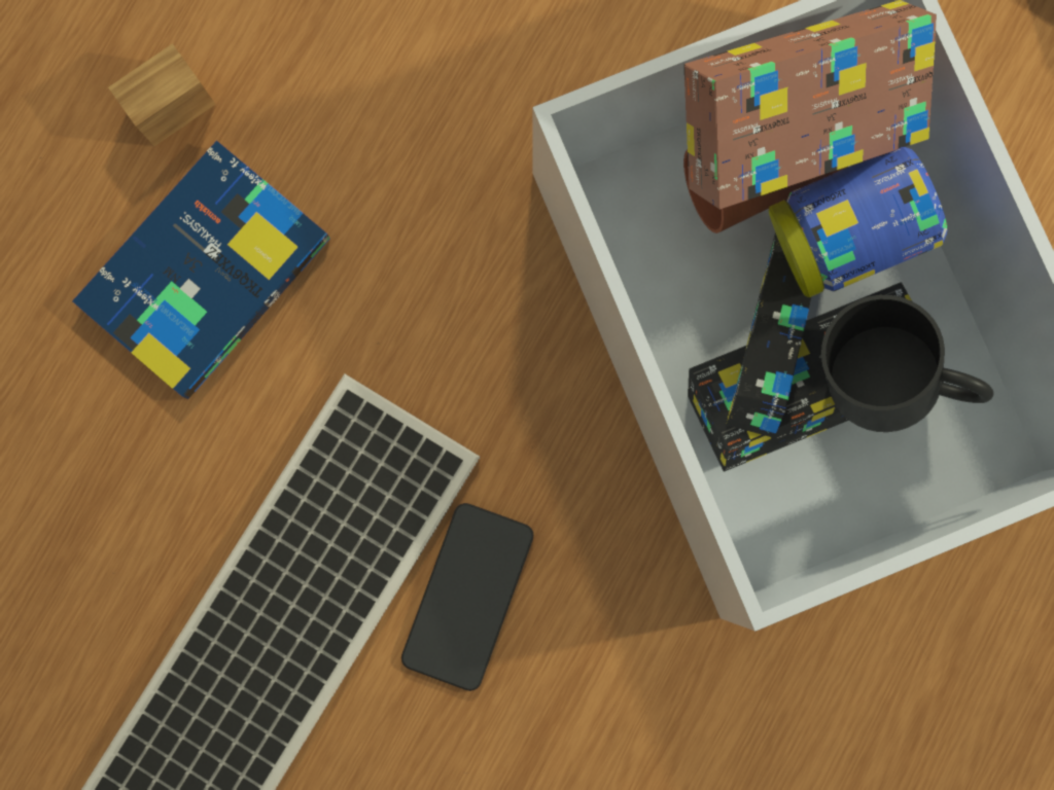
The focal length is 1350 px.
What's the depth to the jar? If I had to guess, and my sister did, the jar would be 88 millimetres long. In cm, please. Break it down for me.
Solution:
Real span: about 11.3 cm
Endpoints: (784, 253), (933, 189)
Span in the image = sqrt((933 - 784)^2 + (253 - 189)^2) = 162 px
Distance = focal length * real span / span in the image = 1350 * 11.3 / 162 = 94.2 cm
